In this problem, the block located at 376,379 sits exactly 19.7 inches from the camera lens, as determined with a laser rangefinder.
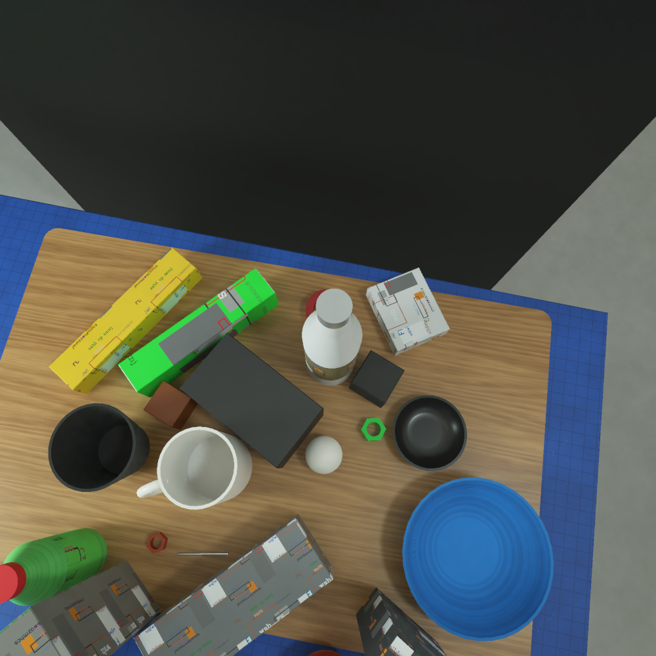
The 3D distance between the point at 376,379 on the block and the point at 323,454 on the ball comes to 3.5 inches.
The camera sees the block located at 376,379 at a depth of 19.7 inches.
